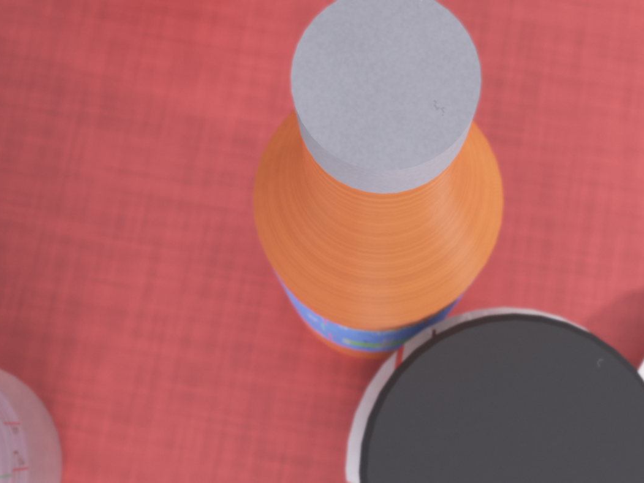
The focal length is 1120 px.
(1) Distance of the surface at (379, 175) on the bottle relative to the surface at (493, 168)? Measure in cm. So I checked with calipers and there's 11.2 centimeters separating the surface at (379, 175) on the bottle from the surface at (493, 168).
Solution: 11.2 centimeters.
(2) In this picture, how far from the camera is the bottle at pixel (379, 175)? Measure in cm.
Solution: 21.9 centimeters.
